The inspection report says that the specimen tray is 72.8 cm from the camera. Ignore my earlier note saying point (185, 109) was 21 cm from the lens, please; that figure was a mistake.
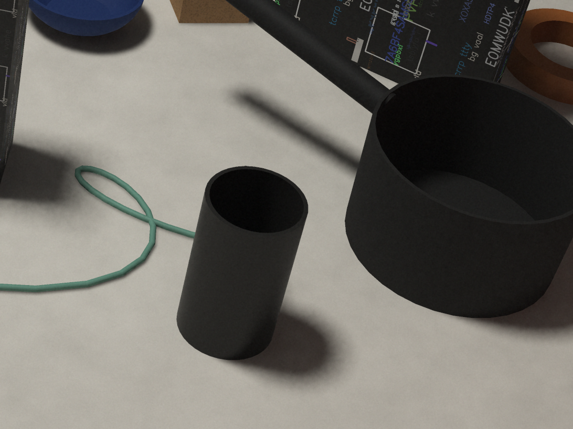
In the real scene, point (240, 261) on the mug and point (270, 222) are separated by 6.5 cm, point to point.
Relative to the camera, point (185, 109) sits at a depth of 124.1 cm.
